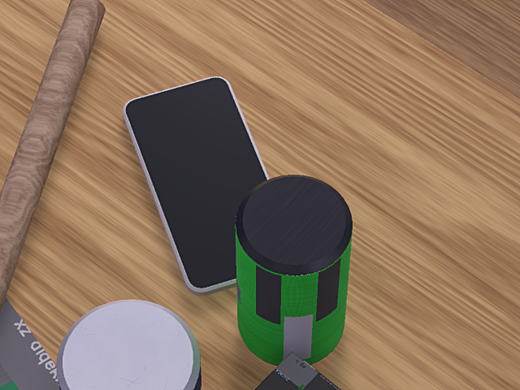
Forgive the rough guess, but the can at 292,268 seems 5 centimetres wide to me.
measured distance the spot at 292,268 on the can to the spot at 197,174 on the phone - 18 centimetres
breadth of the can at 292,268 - 6 centimetres
